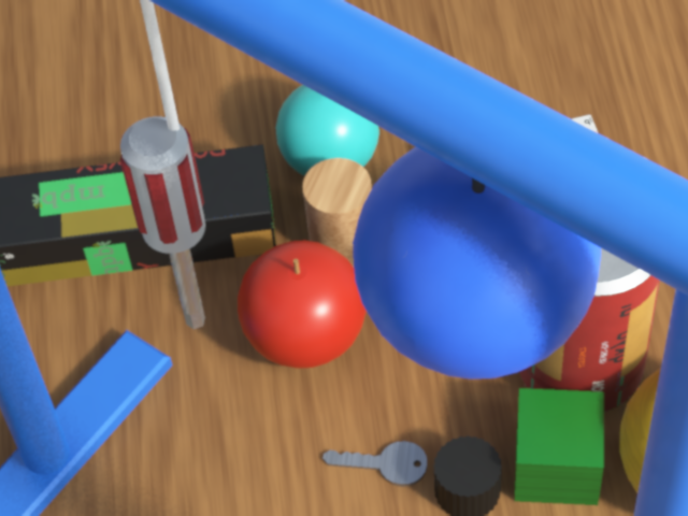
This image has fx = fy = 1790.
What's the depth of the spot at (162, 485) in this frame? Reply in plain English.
About 90.5 cm.
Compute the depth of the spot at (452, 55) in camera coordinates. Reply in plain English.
105.1 cm.
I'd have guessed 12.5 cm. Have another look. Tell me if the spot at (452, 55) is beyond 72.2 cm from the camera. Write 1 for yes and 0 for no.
1
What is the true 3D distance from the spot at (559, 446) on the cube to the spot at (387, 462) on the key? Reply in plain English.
Looks like 9.3 cm.
